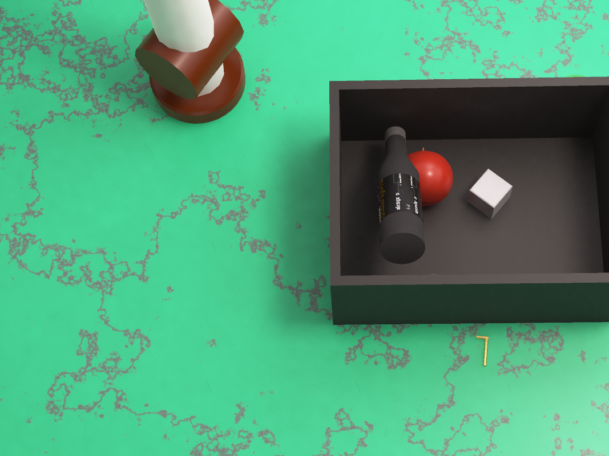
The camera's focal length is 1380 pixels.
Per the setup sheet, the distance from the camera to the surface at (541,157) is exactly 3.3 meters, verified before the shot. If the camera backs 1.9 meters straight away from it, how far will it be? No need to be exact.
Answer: 5.2 meters
